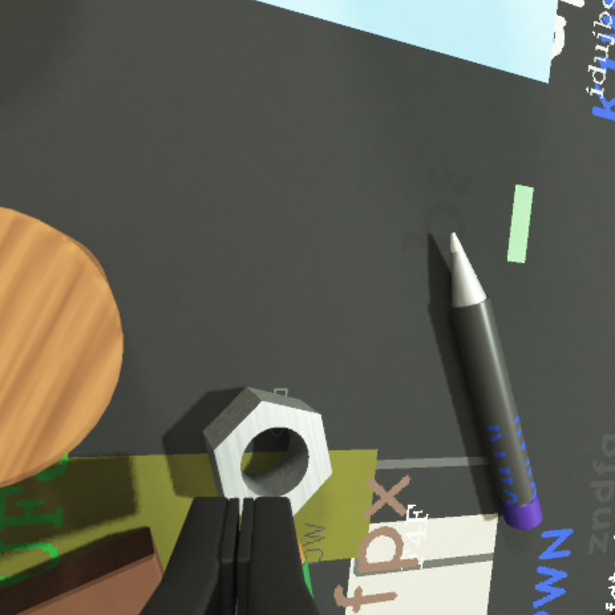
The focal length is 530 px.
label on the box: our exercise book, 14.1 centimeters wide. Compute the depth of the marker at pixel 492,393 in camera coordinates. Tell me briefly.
Estimated at 18.5 centimeters.
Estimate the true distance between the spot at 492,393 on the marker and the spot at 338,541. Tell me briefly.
roughly 7.2 centimeters
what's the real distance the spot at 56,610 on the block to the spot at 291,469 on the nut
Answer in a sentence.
It comes to 7 centimeters.
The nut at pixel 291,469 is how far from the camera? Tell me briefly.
Depth: 16.4 centimeters.
